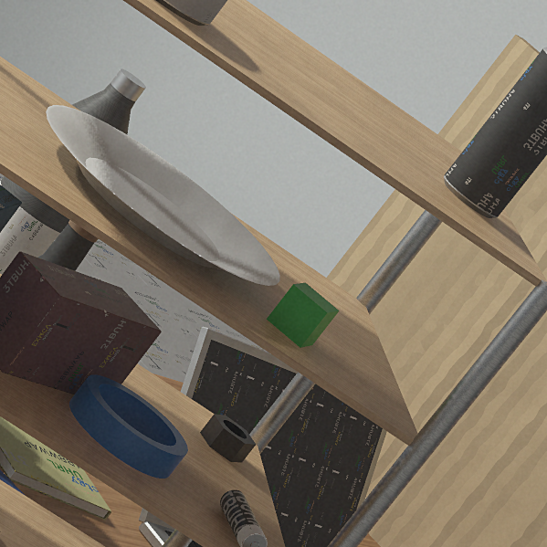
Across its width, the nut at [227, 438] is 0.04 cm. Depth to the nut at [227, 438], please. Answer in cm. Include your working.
0.04 cm can't be right, so I'll go by the picture.
True span ≈ 4.2 cm
Endpoints: (207, 423), (248, 453)
Span in pixels = √((248 − 207)² + (453 − 423)²) = 51 px
Focal length ≈ 2940 px
Depth = focal length × true span ÷ span in pixels = 2940 × 4.2 ÷ 51 = 242.1 cm
